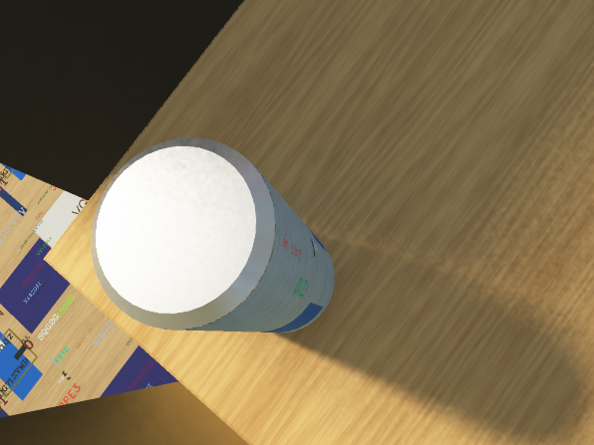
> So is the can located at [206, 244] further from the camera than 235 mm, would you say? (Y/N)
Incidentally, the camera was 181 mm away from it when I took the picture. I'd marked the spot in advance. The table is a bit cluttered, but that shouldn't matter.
N
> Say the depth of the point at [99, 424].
about 612 mm
